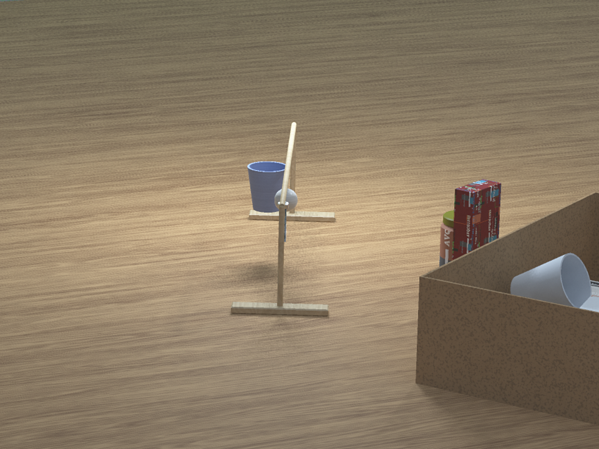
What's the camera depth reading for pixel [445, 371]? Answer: Roughly 3.67 m.
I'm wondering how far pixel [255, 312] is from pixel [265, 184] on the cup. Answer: Roughly 0.31 m in a straight line.
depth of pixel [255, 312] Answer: The depth is 4 m.
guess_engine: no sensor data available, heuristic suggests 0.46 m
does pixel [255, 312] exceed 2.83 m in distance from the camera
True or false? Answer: true
